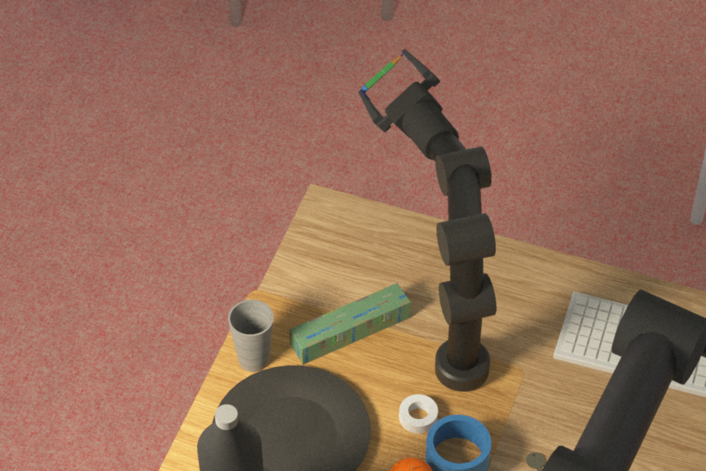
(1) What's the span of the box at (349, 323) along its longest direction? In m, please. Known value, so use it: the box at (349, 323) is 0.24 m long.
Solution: 0.24 m
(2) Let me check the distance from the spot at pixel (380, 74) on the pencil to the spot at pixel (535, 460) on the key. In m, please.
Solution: about 0.82 m
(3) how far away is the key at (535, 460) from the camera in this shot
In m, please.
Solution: about 3.31 m
